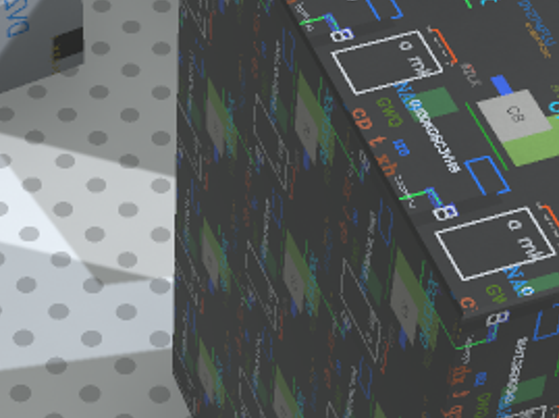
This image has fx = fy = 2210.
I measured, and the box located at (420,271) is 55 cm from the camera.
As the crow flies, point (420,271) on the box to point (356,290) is 5.5 cm.
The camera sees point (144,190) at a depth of 91.1 cm.
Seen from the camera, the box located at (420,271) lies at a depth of 55 cm.
